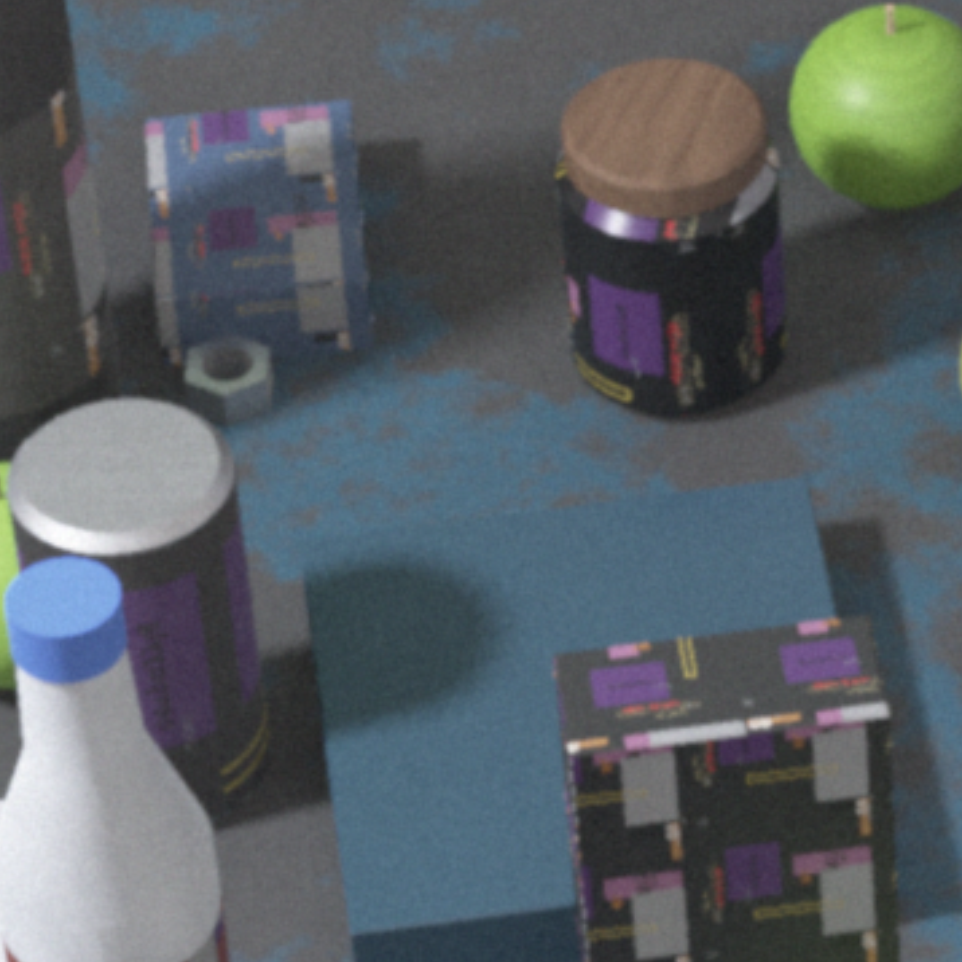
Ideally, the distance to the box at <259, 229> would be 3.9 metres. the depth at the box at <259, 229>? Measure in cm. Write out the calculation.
Actual size ≈ 6.7 cm
Endpoints: (153, 243), (362, 223)
Apparent size = √((362 − 153)² + (243 − 223)²) = 210 px
Focal length ≈ 6950 px
Distance = focal length × actual size ÷ apparent size = 6950 × 6.7 ÷ 210 = 221.7 cm
